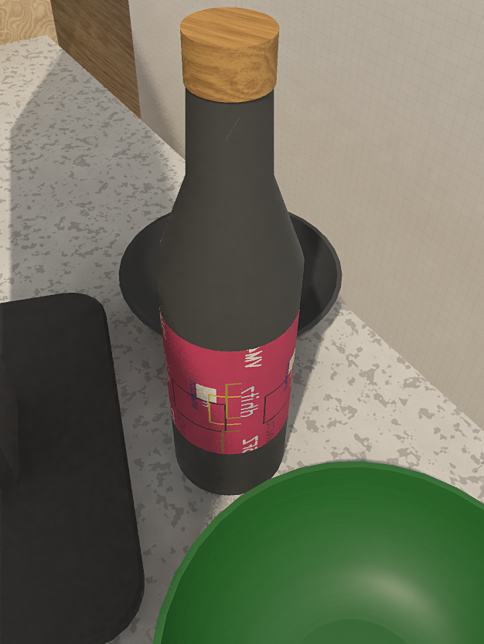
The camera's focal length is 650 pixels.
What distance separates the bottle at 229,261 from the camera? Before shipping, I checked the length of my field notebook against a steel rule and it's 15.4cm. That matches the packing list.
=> 23cm
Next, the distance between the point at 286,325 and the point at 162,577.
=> 14.1cm
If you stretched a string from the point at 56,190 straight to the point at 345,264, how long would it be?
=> 27.2cm
